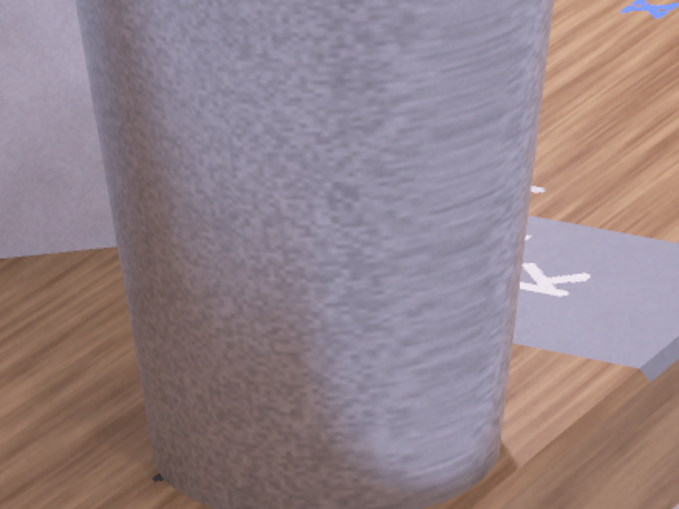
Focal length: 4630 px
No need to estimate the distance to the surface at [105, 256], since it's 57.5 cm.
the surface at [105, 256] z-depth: 57.5 cm
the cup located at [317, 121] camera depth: 47.9 cm
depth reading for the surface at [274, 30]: 47.4 cm
